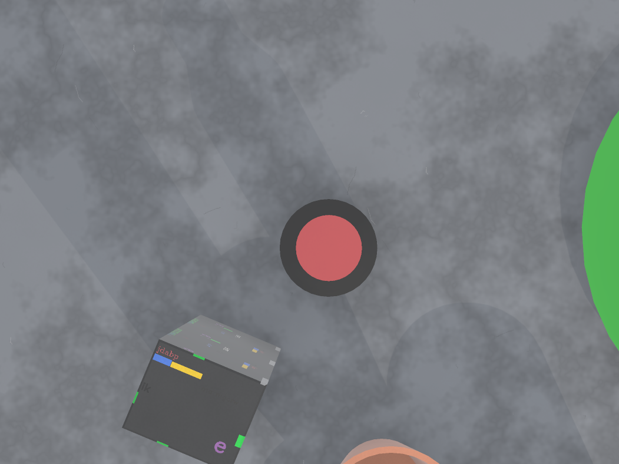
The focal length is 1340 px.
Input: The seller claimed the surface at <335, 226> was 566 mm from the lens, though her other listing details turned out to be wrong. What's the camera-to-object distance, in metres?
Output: 0.609
